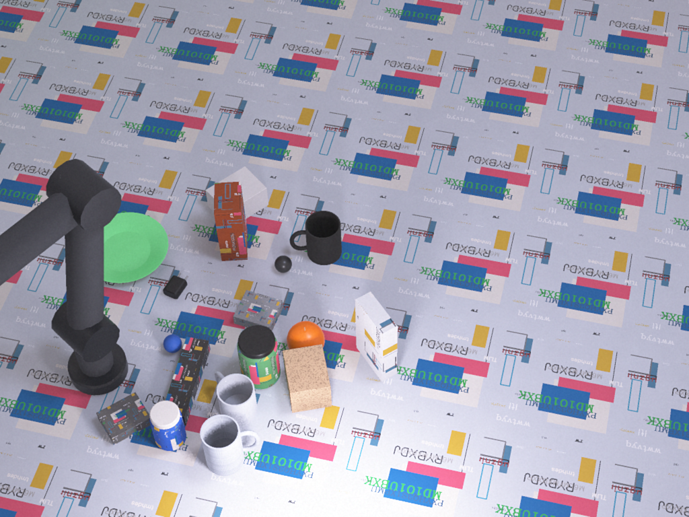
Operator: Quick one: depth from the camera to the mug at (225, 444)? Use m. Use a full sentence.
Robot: The distance between the lens and the mug at (225, 444) is 2.69 meters.
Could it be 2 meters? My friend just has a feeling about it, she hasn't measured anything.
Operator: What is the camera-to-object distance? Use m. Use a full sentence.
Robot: In camera coordinates, the mug at (225, 444) has a depth of 2.69 meters.
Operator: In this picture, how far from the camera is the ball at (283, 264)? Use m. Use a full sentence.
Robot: The ball at (283, 264) has a depth from the camera of 2.91 meters.
